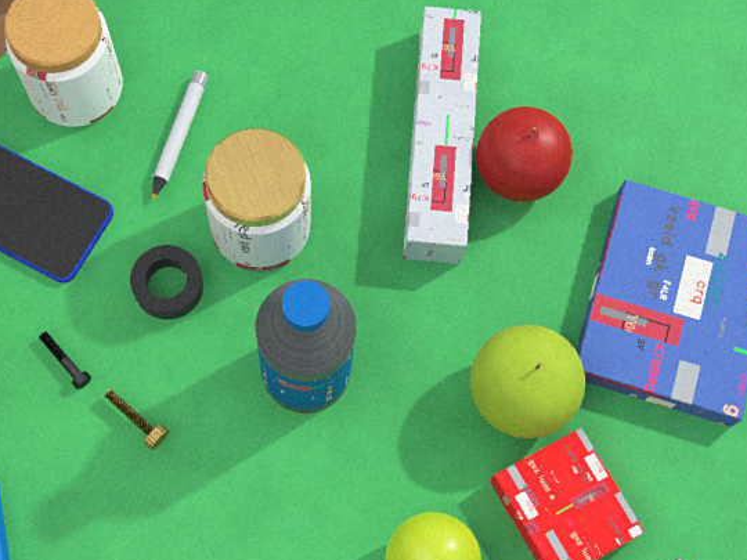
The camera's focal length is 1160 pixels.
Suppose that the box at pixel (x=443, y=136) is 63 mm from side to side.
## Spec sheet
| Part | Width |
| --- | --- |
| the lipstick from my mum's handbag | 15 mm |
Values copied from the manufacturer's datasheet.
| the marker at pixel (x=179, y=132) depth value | 1243 mm |
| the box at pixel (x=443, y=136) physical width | 63 mm |
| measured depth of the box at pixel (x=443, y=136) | 1206 mm |
